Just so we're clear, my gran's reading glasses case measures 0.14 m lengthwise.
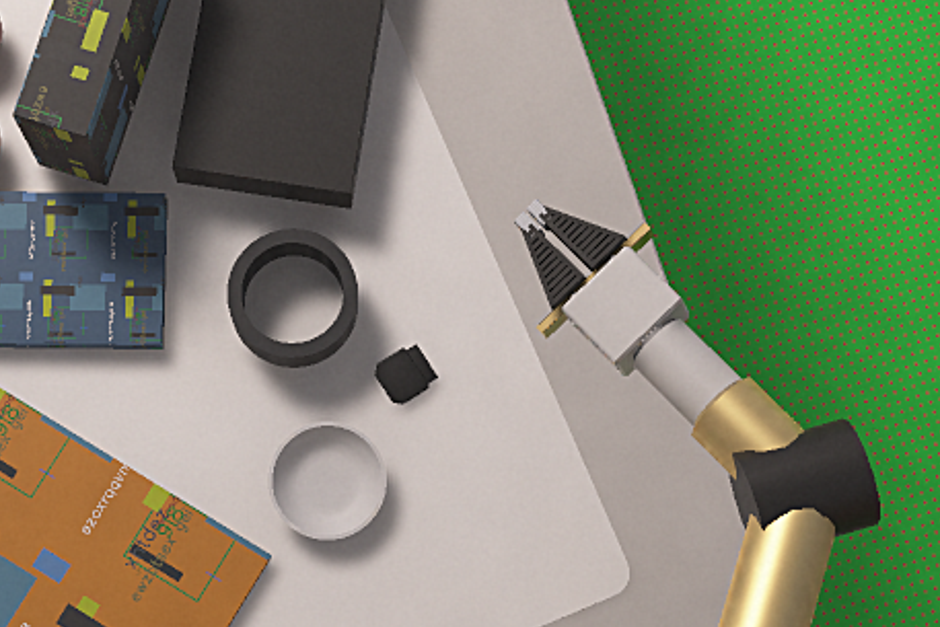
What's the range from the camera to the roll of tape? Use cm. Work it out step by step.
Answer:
Actual size ≈ 9.6 cm
Endpoints: (227, 298), (356, 298)
Apparent size = 356 - 227 = 129 px
Focal length ≈ 2480 px
Depth = focal length × actual size / apparent size = 2480 × 9.6 / 129 = 184.6 cm
